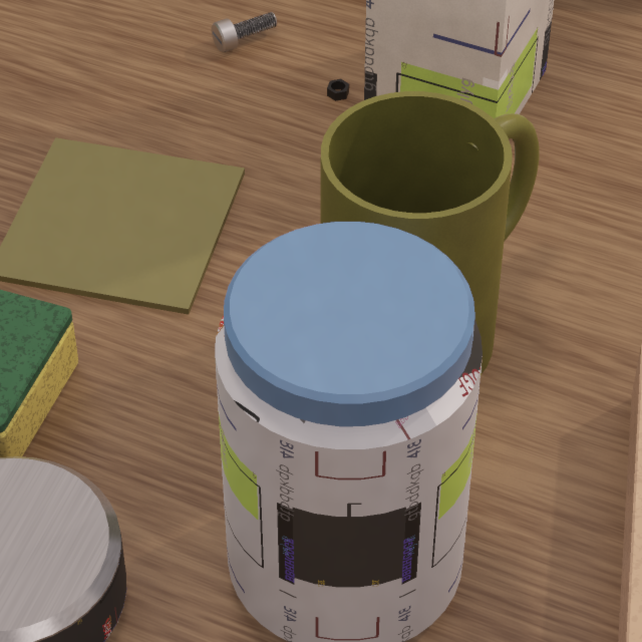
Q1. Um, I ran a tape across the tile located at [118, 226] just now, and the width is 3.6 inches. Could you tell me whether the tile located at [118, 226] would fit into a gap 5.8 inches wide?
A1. yes

